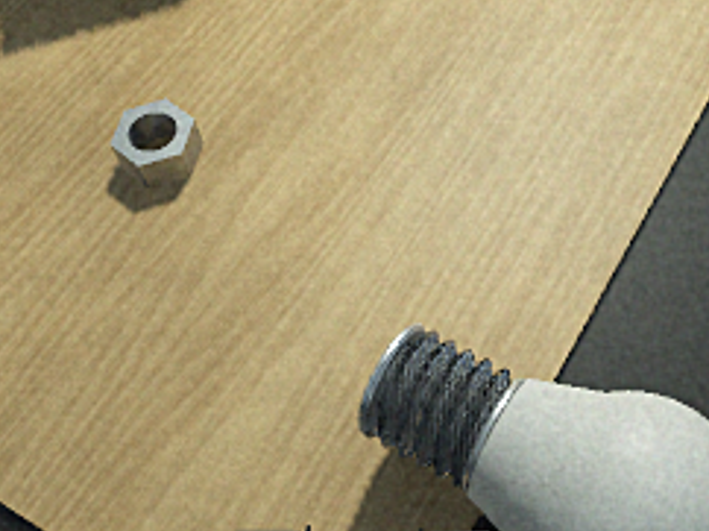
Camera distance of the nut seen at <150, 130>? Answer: about 25.8 cm
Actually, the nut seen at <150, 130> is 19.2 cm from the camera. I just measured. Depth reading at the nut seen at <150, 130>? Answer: 19.2 cm
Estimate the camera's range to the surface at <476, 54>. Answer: about 19.8 cm
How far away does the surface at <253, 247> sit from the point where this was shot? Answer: about 17.9 cm
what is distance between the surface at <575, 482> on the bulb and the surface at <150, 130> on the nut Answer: about 11.3 cm
